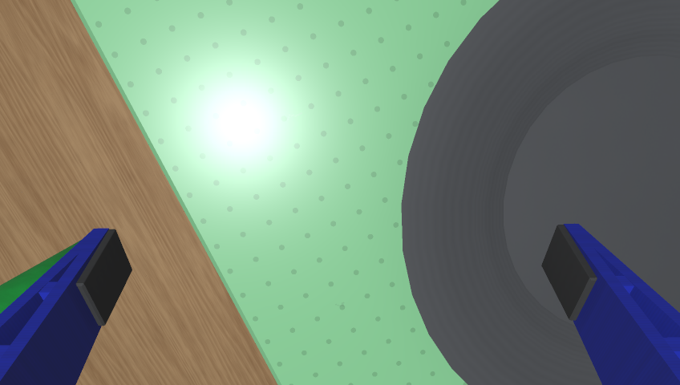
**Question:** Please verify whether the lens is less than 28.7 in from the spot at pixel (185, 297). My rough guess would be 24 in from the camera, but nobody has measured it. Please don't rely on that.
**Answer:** No

